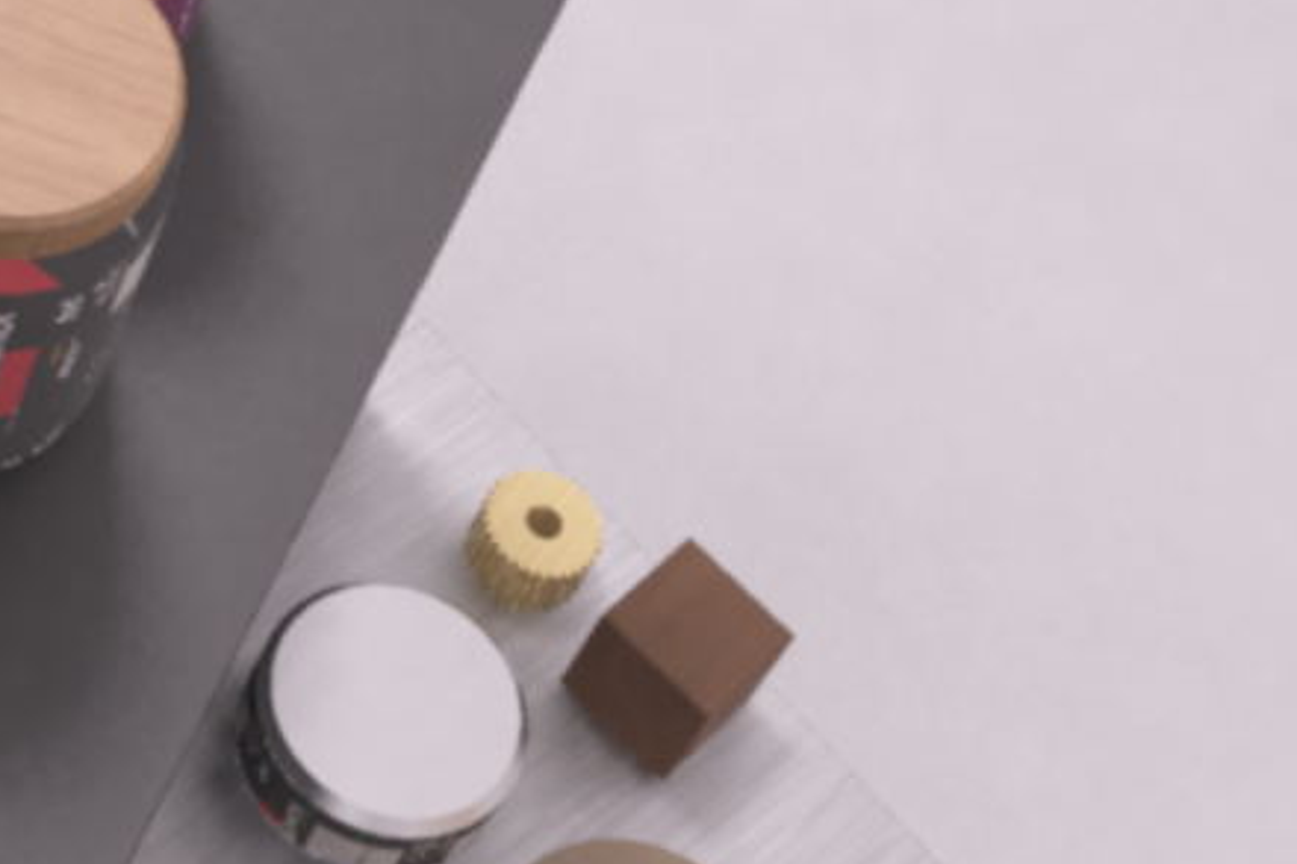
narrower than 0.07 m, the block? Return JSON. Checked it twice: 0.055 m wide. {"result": true}
